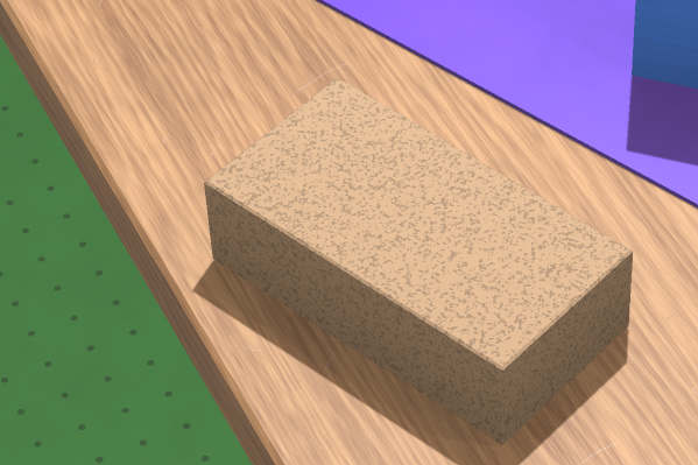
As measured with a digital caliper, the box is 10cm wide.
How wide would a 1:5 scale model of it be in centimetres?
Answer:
2cm
